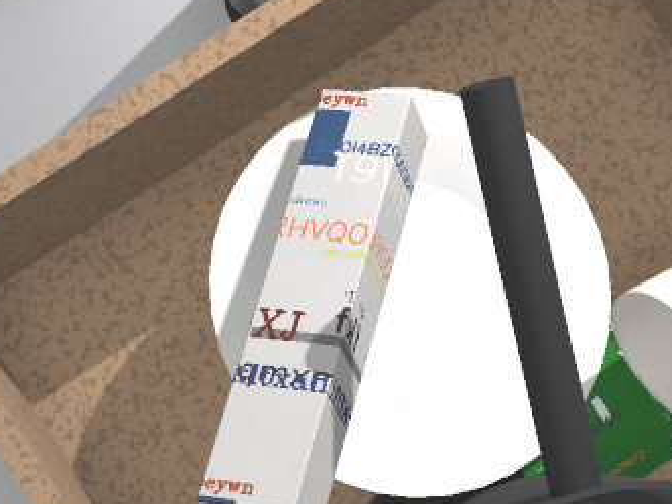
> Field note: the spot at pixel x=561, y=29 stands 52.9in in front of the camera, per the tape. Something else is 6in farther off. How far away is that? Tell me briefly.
Going by the figure you gave, it's 58.9in.
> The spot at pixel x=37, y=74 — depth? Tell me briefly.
It's 52.4in away.
